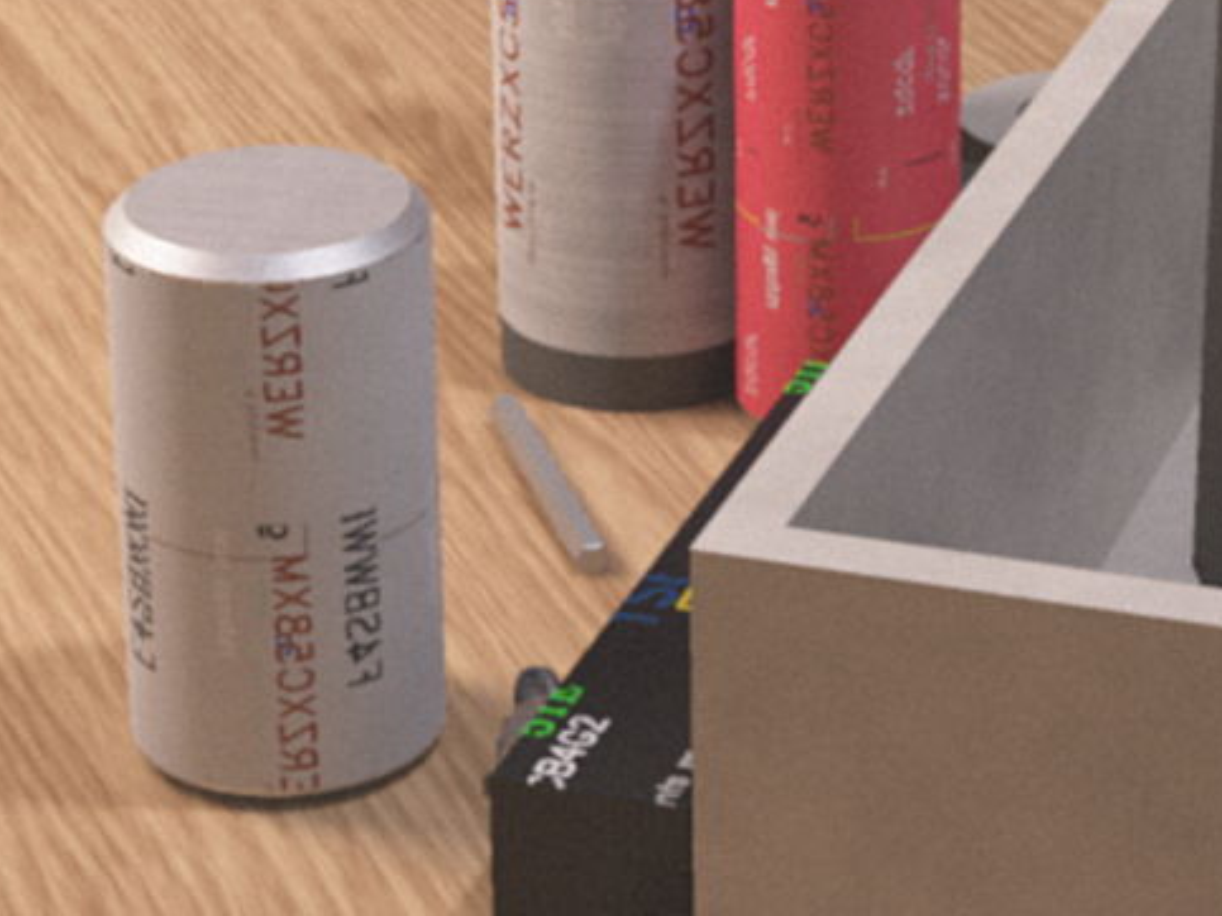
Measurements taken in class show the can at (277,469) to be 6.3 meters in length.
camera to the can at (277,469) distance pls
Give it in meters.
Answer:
Around 0.96 meters
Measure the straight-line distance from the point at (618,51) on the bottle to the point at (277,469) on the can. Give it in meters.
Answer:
Around 0.202 meters
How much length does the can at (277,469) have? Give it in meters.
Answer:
That 6.3 meters doesn't fit this picture. I'd estimate 0.133 meters.
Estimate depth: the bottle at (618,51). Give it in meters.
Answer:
Around 1.135 meters
